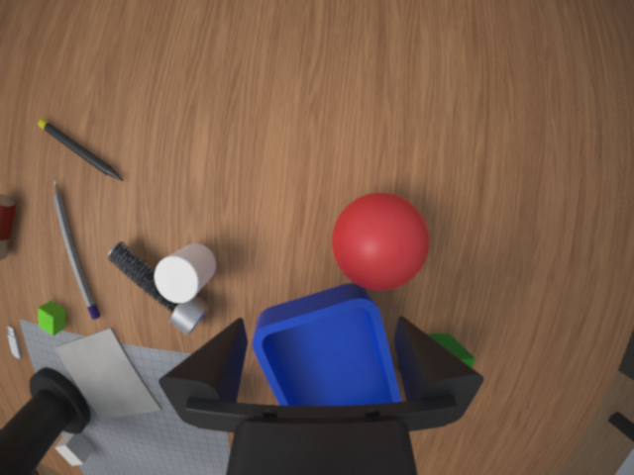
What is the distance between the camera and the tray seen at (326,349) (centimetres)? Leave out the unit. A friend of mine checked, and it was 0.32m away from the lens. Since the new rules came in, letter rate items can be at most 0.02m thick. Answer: 32
